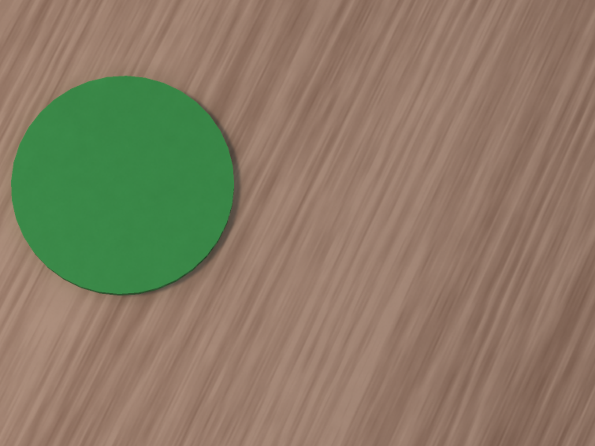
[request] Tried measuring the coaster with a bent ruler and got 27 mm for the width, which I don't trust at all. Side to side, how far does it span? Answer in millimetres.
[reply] Approximately 87 mm.
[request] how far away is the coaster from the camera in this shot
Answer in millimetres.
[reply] Approximately 720 mm.
